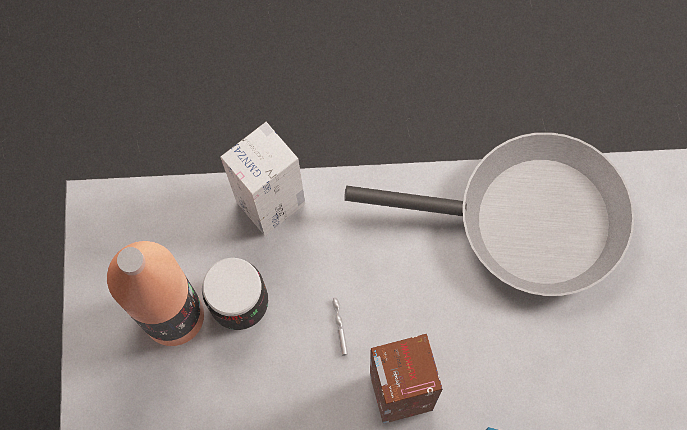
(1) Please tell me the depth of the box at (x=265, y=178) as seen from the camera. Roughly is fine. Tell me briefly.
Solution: Somewhere near 1.5 m.
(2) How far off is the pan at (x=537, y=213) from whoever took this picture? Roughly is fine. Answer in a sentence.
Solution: The camera is 1.6 m from the pan at (x=537, y=213).
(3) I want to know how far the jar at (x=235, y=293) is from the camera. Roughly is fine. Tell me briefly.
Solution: Depth: 1.5 m.
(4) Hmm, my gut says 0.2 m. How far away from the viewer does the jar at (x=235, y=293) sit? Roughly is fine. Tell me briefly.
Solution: Estimated at 1.5 m.
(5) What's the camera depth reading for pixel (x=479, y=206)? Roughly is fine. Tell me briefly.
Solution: 1.6 m from the camera.
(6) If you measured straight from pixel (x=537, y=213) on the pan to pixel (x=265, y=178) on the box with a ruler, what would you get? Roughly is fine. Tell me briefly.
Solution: Approximately 0.4 m.
